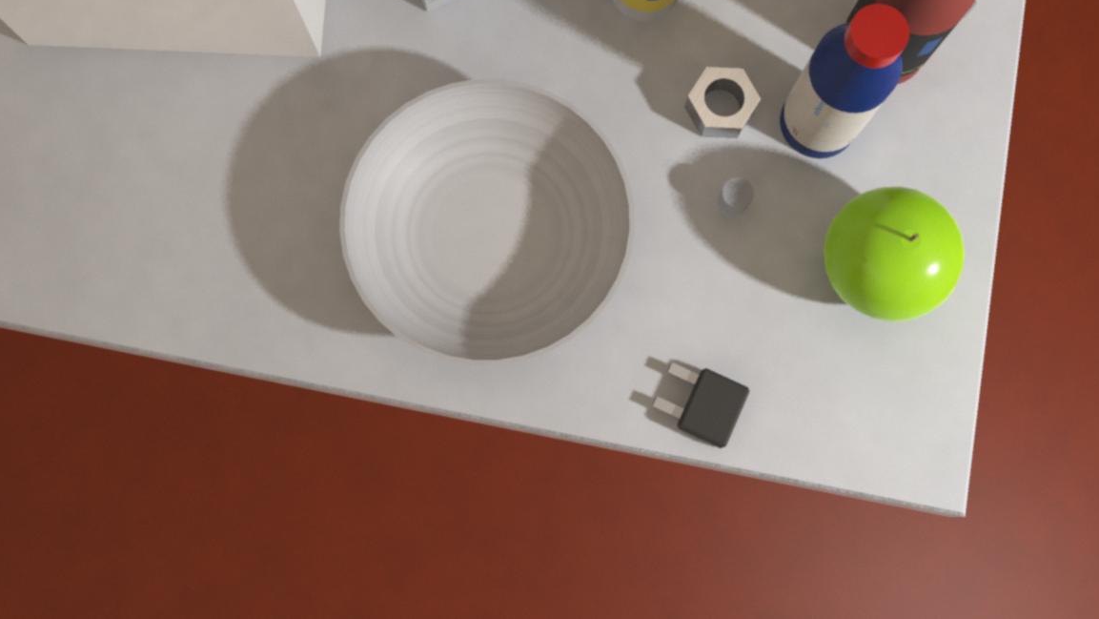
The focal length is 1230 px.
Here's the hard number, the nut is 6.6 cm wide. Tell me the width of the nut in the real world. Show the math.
Real size = 6.6 cm (your figure)
No estimate is needed, so the answer is 6.6 cm.
